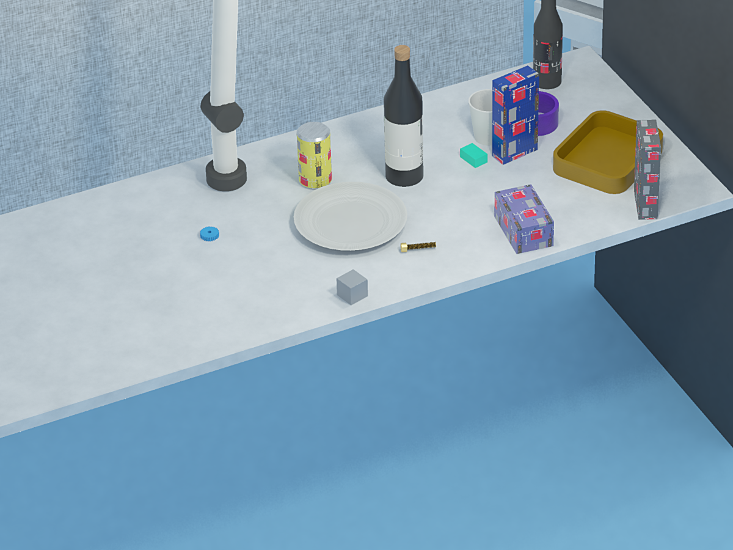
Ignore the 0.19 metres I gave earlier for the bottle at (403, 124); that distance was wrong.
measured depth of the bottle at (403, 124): 5.6 metres
